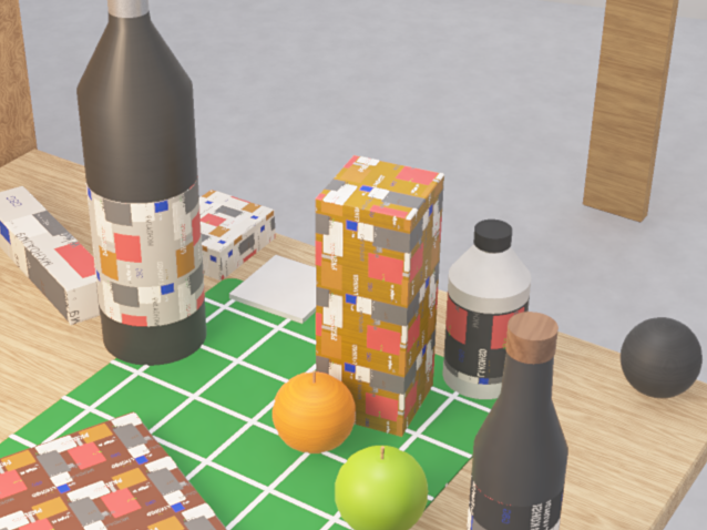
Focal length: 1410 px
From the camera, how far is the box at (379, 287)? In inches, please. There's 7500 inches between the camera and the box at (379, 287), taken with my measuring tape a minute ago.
It looks closer to 40.8 inches, so I'd double-check that 7500 inches.

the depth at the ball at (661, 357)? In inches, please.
43.7 inches

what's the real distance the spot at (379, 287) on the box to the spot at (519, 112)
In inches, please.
101 inches

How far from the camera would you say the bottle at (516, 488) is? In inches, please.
34 inches

